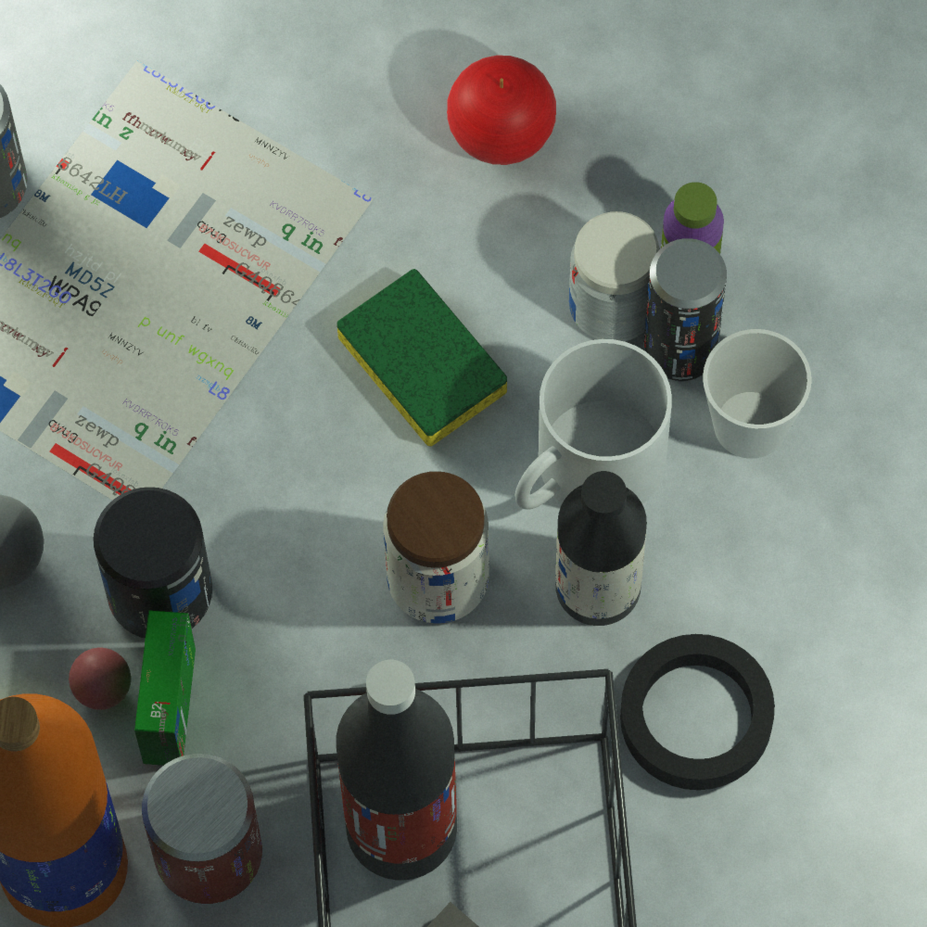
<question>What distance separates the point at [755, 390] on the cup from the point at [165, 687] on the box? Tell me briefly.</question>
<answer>Estimated: 48 cm.</answer>
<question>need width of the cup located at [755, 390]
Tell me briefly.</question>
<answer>7 cm or so.</answer>
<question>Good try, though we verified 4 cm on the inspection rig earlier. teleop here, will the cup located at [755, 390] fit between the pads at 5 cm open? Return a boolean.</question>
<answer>True</answer>
